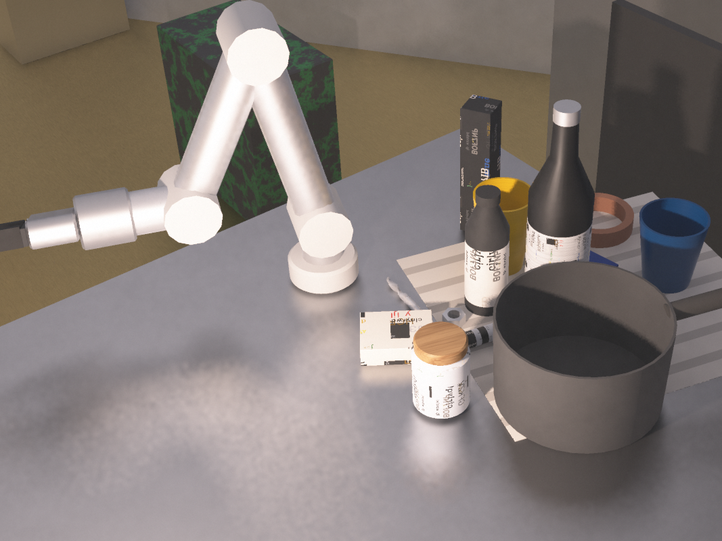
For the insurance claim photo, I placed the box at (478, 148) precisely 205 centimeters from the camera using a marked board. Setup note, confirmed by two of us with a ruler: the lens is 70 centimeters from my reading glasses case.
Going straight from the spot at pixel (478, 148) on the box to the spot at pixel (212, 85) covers 51 centimeters.
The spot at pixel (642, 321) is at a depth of 183 centimeters.
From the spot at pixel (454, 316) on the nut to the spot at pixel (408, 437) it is 29 centimeters.
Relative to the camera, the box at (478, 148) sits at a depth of 205 centimeters.
